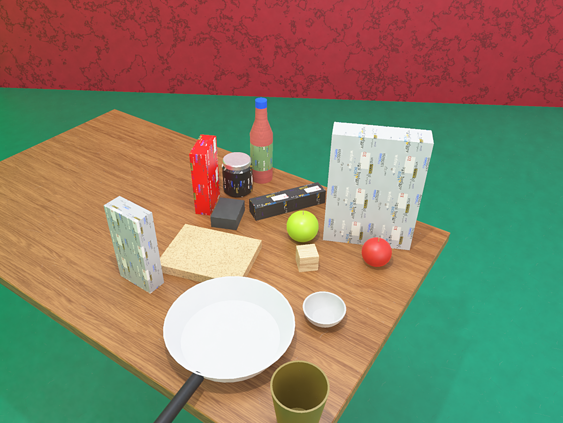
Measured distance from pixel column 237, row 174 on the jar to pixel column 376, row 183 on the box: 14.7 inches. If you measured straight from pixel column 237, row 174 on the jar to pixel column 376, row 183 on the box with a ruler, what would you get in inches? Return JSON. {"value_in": 14.7}
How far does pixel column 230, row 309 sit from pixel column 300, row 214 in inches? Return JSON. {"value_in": 11}
